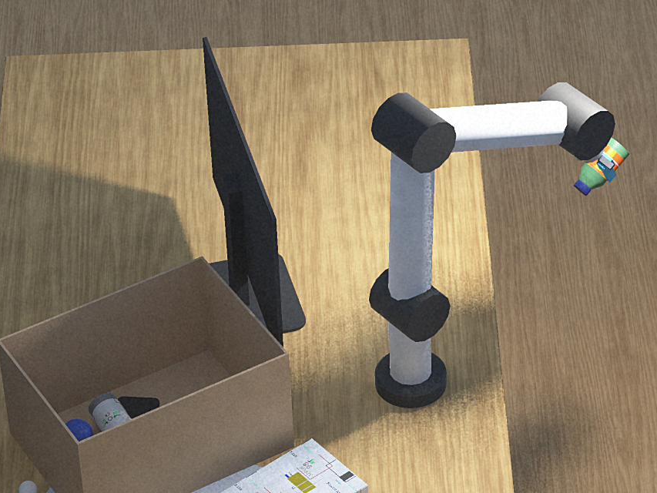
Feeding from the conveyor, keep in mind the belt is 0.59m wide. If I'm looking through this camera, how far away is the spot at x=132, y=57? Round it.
5.9m

